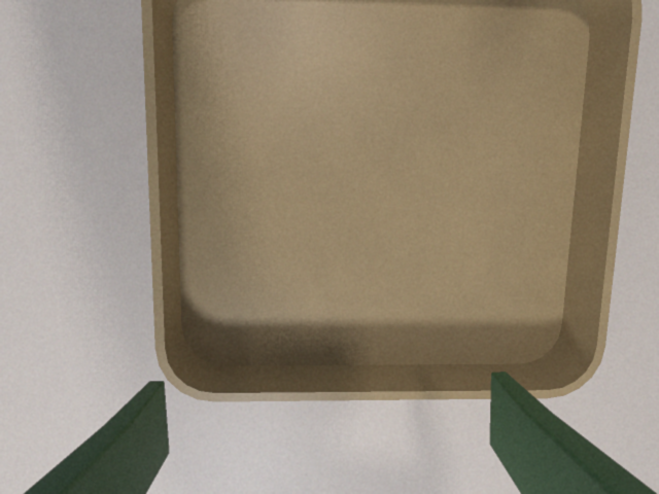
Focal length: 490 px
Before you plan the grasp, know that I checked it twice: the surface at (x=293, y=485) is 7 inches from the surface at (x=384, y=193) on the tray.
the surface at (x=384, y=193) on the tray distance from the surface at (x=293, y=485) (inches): 7
